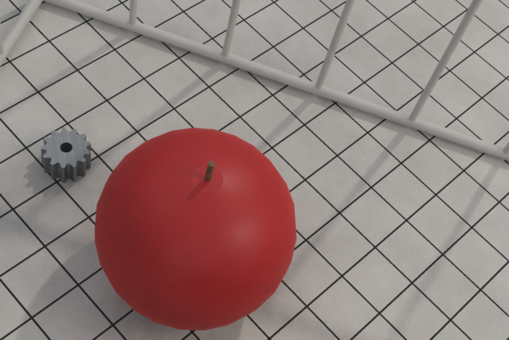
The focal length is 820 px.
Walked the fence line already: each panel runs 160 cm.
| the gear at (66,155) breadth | 2.2 cm. |
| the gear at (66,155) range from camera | 37.2 cm. |
